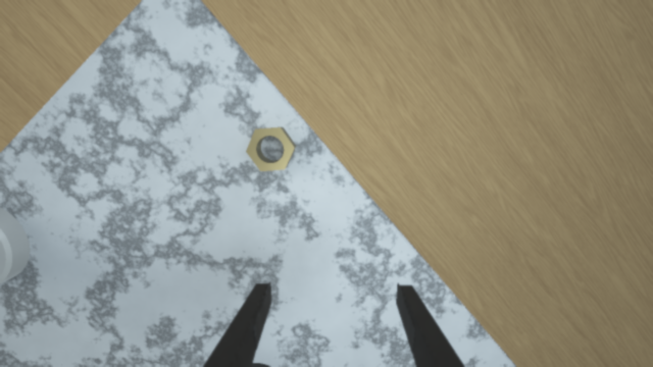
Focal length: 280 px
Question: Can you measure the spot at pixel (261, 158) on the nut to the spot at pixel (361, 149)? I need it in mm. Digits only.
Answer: 808

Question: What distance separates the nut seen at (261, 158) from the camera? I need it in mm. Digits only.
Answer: 262

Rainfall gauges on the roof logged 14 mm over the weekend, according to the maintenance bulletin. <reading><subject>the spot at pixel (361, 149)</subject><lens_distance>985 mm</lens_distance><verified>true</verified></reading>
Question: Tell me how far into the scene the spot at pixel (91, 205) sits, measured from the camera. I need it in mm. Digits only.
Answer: 269

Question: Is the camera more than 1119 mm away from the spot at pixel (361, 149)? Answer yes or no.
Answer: no

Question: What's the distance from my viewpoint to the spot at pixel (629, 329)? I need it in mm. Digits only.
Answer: 1160

